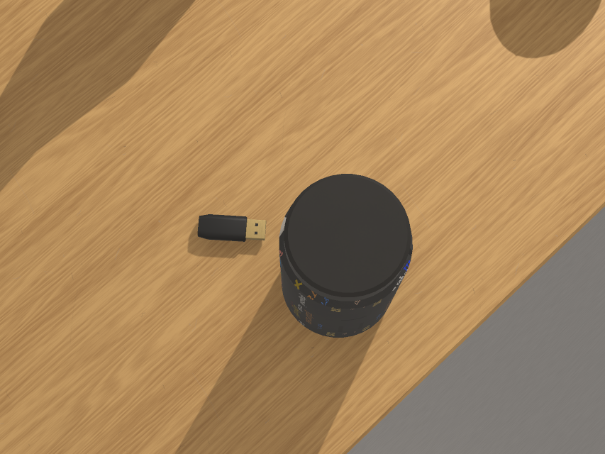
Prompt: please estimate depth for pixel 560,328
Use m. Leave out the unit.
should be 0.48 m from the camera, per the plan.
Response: 1.396

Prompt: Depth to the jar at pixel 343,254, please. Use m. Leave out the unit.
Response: 0.518

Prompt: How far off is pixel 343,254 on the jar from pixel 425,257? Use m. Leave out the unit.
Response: 0.144

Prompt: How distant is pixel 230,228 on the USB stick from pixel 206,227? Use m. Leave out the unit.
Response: 0.015

